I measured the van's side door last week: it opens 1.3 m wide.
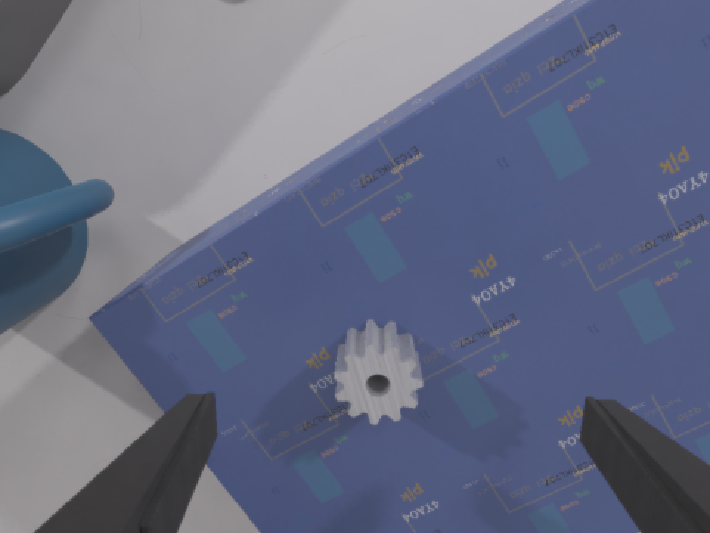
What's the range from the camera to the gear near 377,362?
0.132 m

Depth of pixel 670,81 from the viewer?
0.126 m

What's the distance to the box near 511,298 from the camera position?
0.143 m

